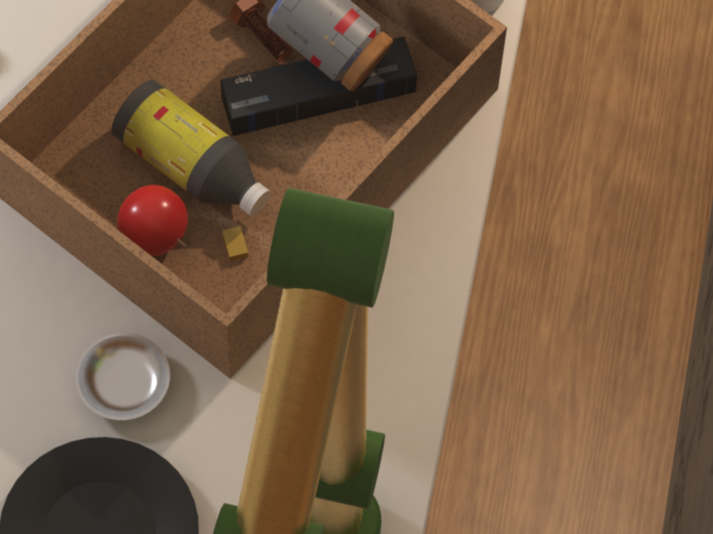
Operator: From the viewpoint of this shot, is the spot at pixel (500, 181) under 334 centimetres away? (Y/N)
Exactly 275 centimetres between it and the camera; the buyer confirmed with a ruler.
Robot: Y
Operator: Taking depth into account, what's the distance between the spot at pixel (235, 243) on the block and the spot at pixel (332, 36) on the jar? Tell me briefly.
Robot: Straight line: 17 centimetres.
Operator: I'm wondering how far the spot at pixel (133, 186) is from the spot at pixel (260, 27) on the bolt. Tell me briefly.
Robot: I get 16 centimetres.
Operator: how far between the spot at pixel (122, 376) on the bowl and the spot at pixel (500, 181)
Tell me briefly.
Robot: I get 96 centimetres.
